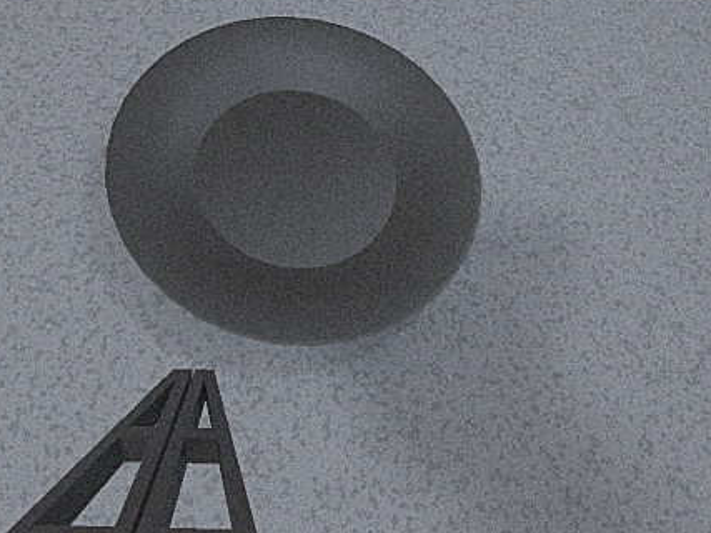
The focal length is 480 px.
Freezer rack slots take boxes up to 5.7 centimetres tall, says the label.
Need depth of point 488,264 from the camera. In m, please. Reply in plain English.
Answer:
I'd estimate 0.323 m.
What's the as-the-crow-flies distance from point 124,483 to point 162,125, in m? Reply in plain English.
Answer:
About 0.201 m apart.
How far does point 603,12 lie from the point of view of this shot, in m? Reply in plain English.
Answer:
Roughly 0.431 m.
